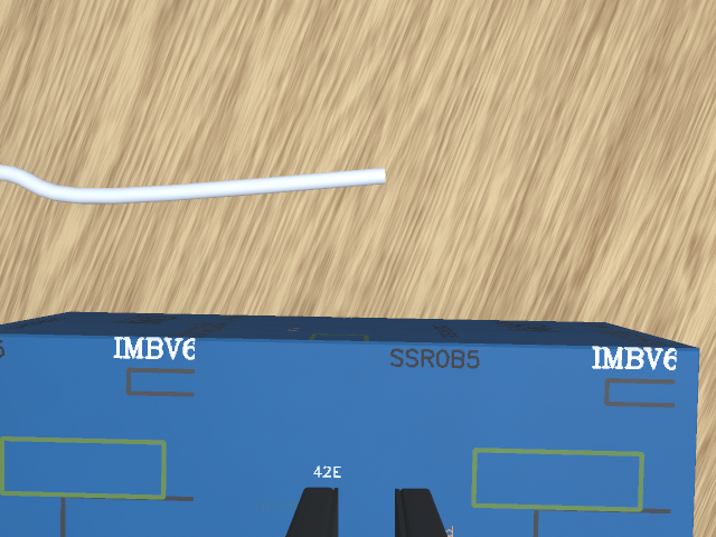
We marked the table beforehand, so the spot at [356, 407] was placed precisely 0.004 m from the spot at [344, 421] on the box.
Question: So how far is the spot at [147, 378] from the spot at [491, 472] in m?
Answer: 0.078

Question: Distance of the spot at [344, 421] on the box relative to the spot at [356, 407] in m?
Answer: 0.004

